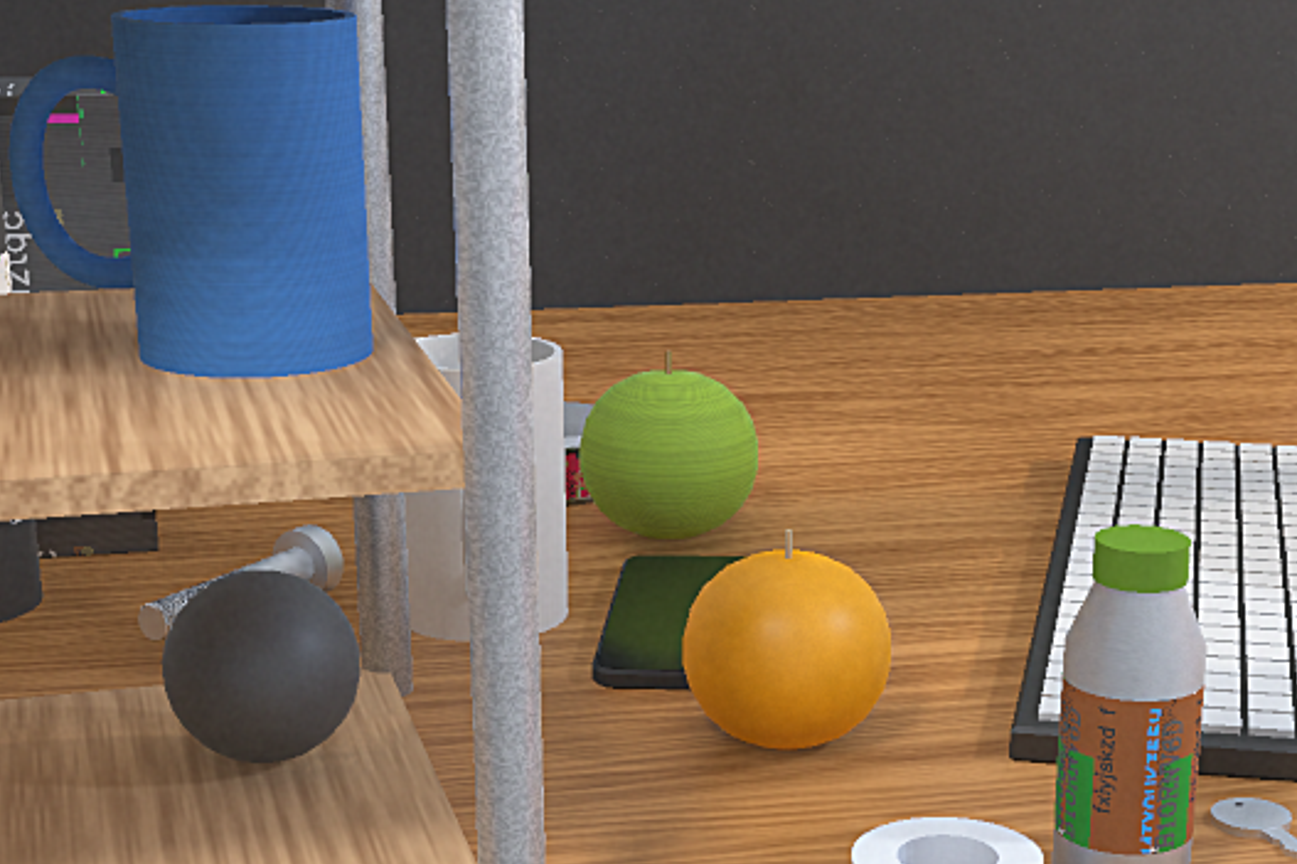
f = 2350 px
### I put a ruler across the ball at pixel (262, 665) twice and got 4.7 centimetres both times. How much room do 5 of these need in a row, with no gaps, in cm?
23.5

